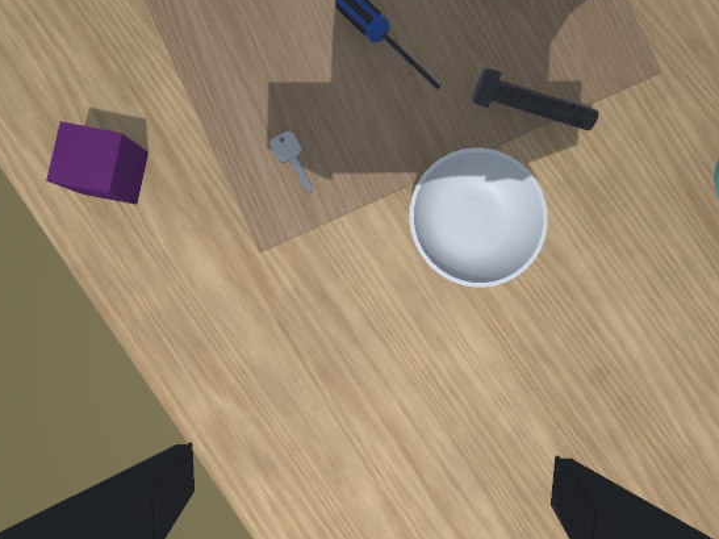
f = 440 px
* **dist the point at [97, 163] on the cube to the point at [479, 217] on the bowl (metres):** 0.262
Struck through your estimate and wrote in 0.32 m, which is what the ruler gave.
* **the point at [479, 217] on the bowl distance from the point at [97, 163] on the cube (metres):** 0.32
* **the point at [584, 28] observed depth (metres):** 0.419
